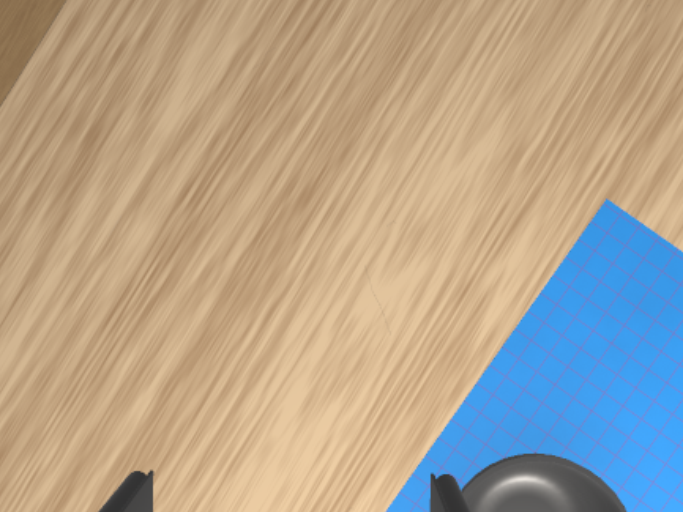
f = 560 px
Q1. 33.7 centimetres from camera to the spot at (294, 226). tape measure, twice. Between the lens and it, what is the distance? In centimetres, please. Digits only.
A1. 33.7

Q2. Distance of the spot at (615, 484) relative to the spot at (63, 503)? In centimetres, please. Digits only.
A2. 32.5

